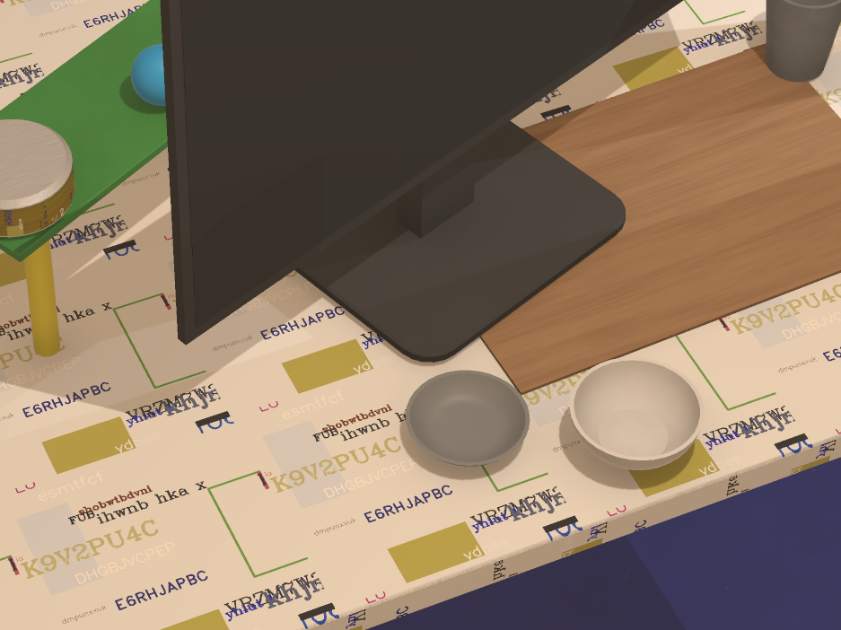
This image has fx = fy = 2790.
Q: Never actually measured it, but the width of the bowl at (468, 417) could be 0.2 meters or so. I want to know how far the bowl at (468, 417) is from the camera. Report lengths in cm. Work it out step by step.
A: Physical size ≈ 8.4 cm
Endpoints: (406, 418), (529, 418)
Apparent size = 529 - 406 = 123 px
Distance = focal length * physical size / apparent size = 2790 * 8.4 / 123 = 190.5 cm
